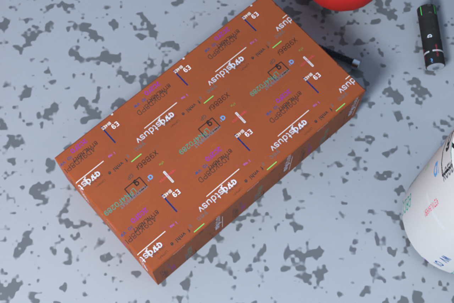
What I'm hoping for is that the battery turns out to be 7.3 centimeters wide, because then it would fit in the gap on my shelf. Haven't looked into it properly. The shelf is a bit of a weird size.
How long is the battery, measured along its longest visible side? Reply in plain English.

The overall length of the battery works out to 5.3 centimeters.

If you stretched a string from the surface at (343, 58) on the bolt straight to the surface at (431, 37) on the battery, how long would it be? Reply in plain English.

In the real scene, the surface at (343, 58) on the bolt and the surface at (431, 37) on the battery are separated by 6.7 centimeters, point to point.

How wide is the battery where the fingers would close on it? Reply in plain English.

The physical width of the battery comes out to 1.4 centimeters.

